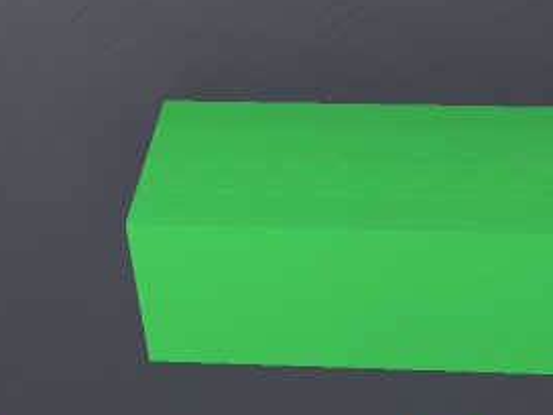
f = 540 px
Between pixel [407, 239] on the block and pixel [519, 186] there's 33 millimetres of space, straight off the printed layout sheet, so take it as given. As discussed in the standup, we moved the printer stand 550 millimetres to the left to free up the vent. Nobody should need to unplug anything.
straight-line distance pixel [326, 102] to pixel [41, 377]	173 millimetres
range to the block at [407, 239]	115 millimetres
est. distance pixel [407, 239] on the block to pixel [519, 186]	33 millimetres
